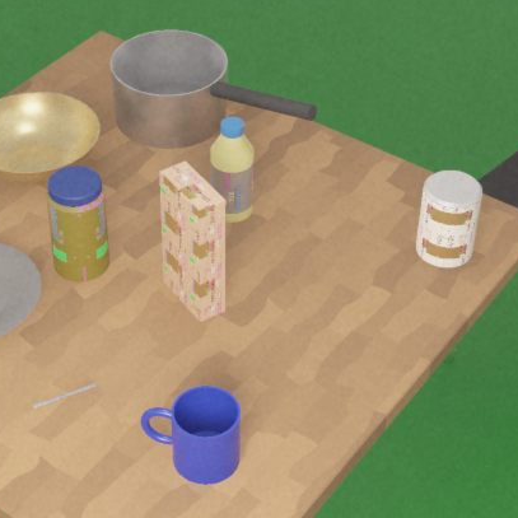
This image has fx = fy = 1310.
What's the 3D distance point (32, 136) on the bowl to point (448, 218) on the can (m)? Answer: 0.63 meters
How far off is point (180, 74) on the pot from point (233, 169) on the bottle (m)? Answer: 0.34 meters
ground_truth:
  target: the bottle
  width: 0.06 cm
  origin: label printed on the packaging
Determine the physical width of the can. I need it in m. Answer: 0.07 meters
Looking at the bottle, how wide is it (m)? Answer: I think there's been a mix-up: it looks like 0.06 meters, not 0.06 cm.
